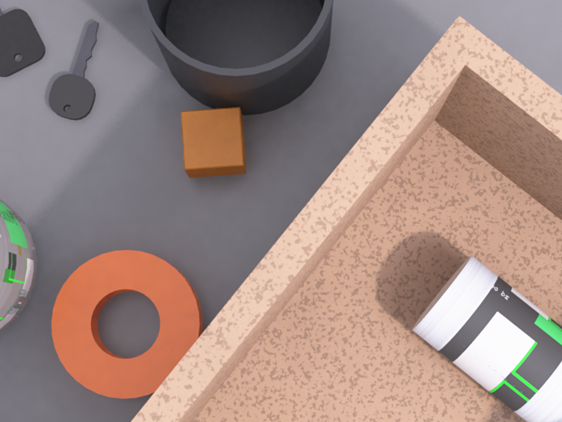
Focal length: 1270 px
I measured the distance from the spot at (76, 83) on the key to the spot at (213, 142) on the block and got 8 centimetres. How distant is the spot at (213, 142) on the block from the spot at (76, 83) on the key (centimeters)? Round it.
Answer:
8 centimetres
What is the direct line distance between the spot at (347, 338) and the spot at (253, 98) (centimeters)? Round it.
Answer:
12 centimetres
